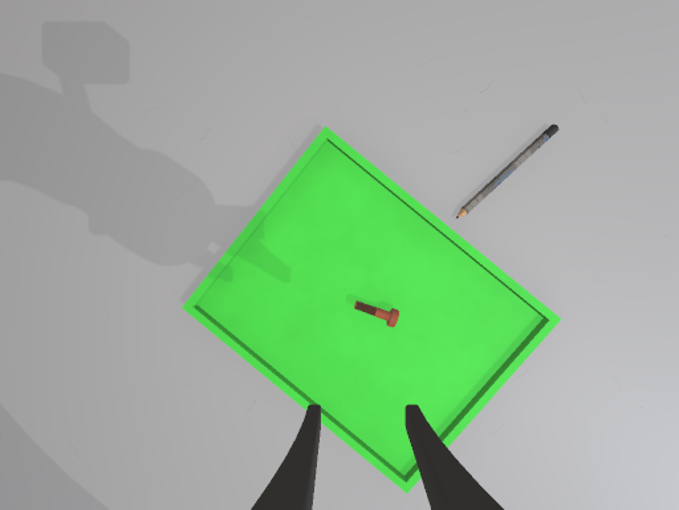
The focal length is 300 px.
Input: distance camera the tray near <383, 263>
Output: around 25.6 cm
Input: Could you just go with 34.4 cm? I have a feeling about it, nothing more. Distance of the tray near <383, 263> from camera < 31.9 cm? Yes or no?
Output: yes
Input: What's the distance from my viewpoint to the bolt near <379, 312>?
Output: around 24.7 cm
